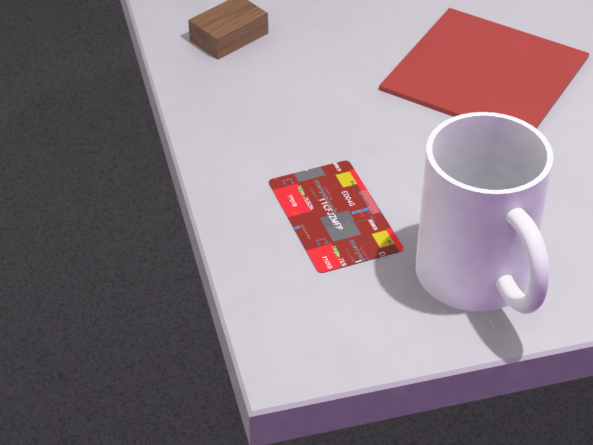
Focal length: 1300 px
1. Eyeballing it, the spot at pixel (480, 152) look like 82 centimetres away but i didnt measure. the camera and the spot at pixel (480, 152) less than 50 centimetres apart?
no
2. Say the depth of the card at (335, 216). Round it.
77 centimetres
